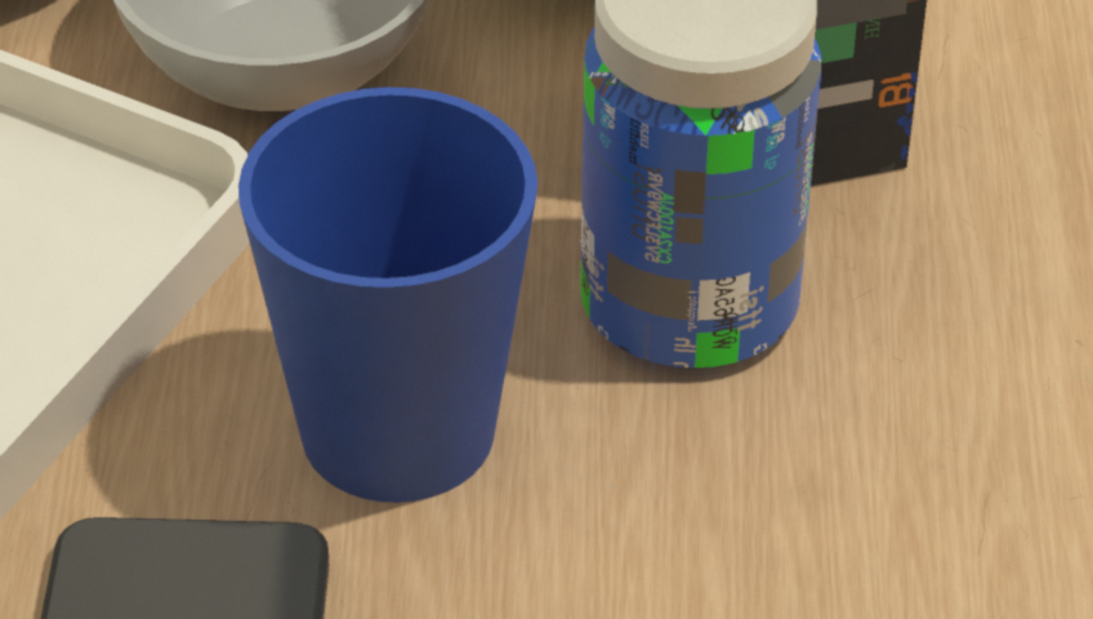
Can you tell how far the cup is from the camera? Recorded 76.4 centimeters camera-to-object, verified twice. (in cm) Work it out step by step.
Distance from the camera ≈ 76.4 cm (as stated)
No estimate is needed, so the answer is 76.4 cm.
